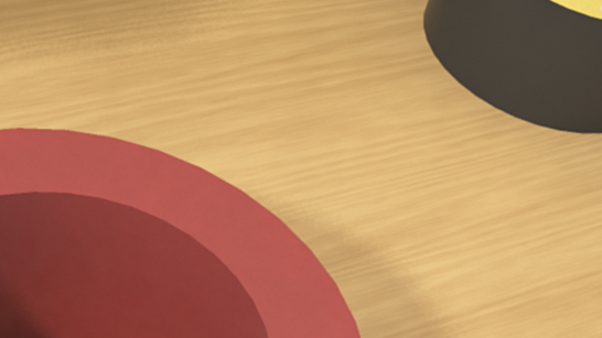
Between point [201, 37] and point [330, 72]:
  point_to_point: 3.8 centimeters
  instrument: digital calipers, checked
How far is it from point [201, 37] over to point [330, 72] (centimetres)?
3.8 centimeters.

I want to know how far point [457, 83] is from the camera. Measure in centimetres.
42.2 centimeters.

